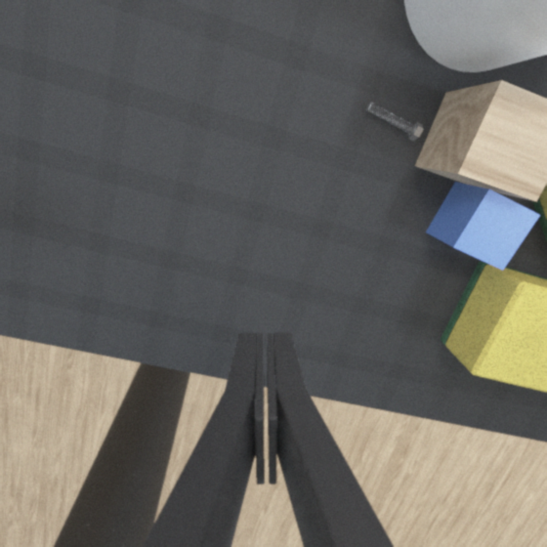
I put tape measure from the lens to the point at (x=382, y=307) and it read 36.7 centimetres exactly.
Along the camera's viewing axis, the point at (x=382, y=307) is 36.7 centimetres out.
